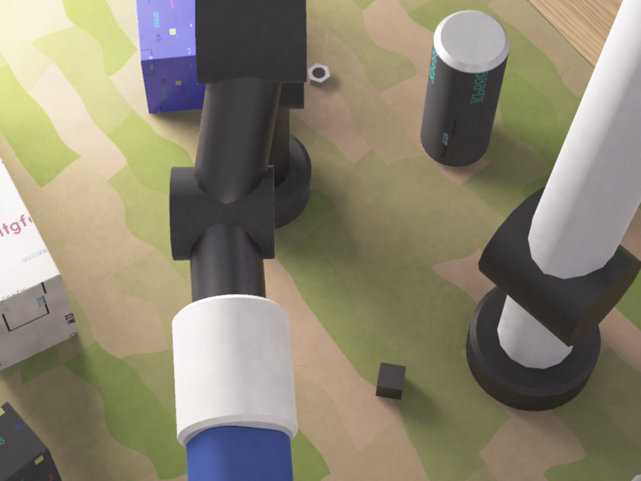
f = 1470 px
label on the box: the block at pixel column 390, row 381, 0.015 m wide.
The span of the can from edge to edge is 0.044 m.
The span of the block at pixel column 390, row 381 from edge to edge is 0.015 m.
